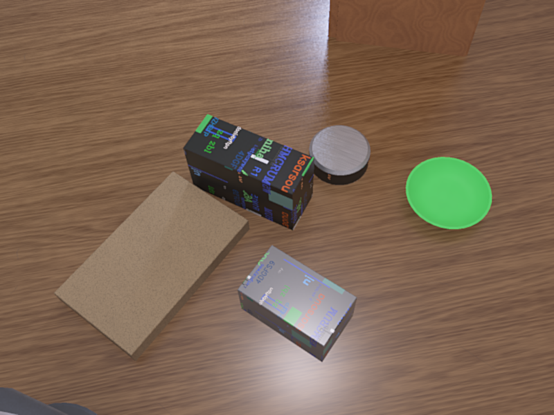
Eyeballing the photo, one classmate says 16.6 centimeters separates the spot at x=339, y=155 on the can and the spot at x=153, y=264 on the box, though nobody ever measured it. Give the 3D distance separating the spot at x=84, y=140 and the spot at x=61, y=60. Measured point to point, the spot at x=84, y=140 and the spot at x=61, y=60 are 17.4 centimeters apart.
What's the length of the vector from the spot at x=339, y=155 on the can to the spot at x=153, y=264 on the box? The spot at x=339, y=155 on the can and the spot at x=153, y=264 on the box are 29.1 centimeters apart.
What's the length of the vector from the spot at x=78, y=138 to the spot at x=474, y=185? The straight-line distance between the spot at x=78, y=138 and the spot at x=474, y=185 is 57.8 centimeters.
